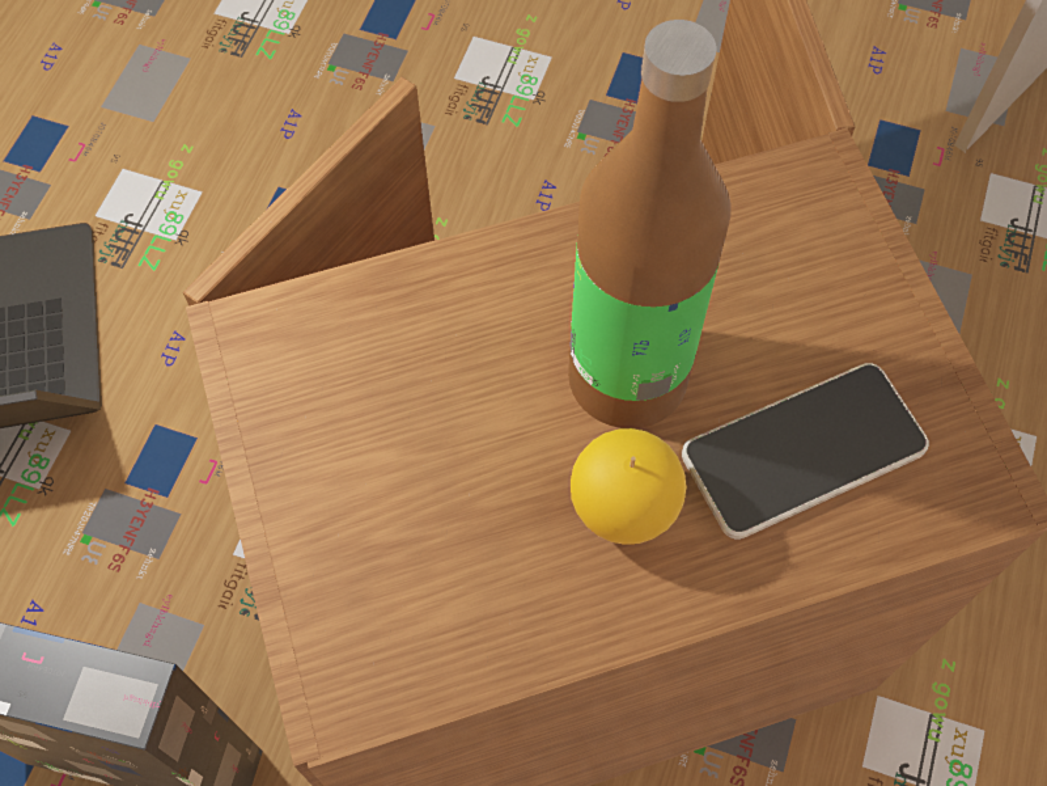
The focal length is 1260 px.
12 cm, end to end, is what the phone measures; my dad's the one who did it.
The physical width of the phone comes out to 5.8 cm.
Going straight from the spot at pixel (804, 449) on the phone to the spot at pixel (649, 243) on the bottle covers 19 cm.
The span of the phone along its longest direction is 12 cm.
